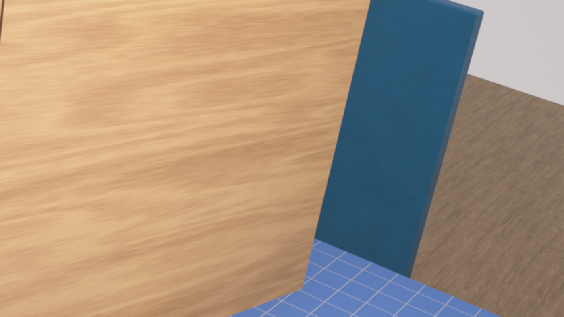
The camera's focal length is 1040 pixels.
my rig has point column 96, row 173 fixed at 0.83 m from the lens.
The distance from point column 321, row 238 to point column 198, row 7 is 1.313 m.
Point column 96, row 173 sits 0.83 m from the camera.
